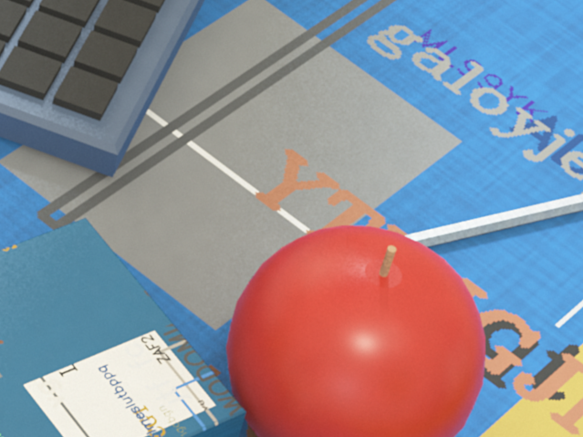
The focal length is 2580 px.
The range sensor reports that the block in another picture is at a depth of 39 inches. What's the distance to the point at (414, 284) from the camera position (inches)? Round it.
Approximately 28 inches.
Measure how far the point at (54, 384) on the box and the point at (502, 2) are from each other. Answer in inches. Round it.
Approximately 11 inches.
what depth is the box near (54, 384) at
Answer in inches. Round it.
The depth is 28 inches.
